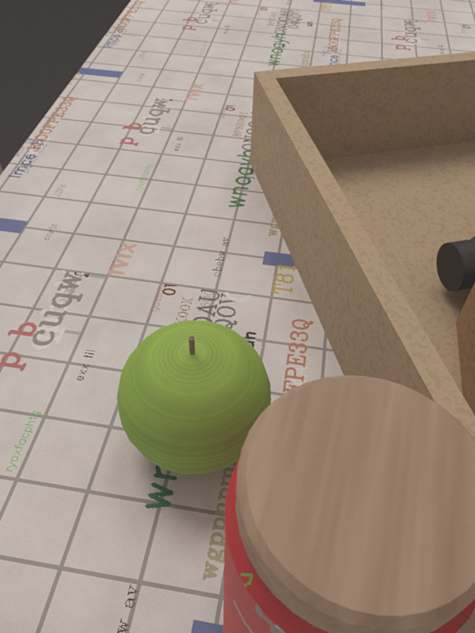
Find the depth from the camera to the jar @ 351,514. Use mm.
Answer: 123
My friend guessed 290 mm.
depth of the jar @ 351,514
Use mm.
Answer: 123
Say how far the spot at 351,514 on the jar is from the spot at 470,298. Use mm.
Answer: 236
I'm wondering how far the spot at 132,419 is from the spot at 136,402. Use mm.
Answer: 9
